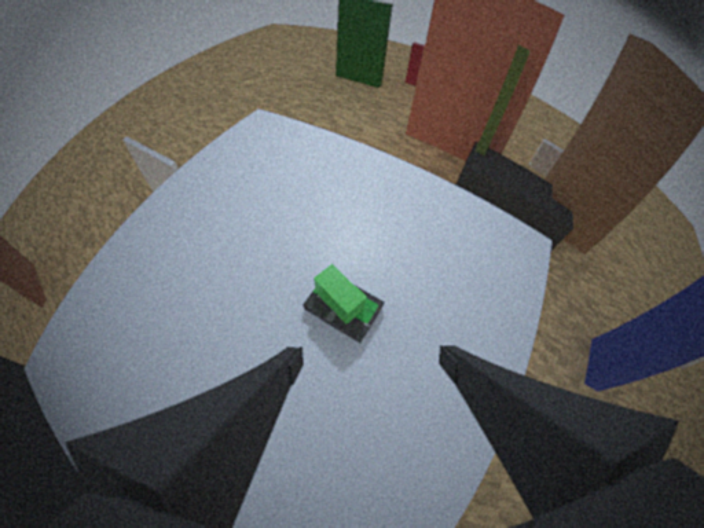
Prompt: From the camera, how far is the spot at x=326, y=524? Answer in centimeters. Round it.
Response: around 25 cm

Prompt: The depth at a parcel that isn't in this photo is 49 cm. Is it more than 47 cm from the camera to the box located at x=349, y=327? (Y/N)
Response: N

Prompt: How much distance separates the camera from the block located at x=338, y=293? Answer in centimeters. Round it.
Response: around 34 cm

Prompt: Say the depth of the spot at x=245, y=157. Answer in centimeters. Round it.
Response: around 55 cm

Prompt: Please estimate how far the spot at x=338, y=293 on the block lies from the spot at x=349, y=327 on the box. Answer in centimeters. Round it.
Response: around 6 cm

